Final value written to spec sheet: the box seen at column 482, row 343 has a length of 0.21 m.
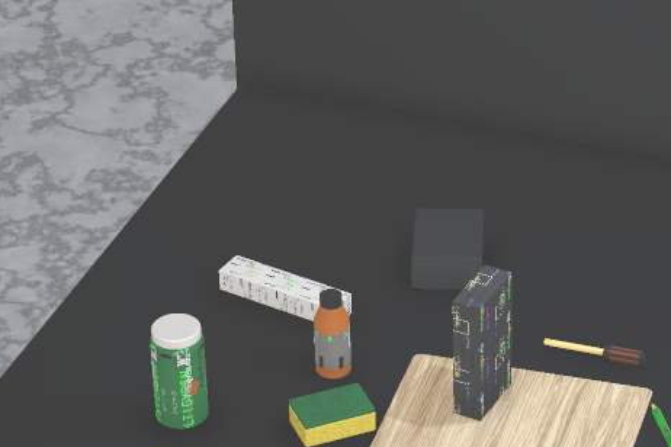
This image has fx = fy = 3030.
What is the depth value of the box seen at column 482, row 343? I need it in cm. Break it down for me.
Actual size = 21.0 cm (as stated)
Edges: (481, 420), (483, 267)
Size in pixels = sqrt((483 - 481)^2 + (420 - 267)^2) = 153 px
Depth = focal length * actual size / size in pixels = 3030 * 21.0 / 153 = 415.9 cm
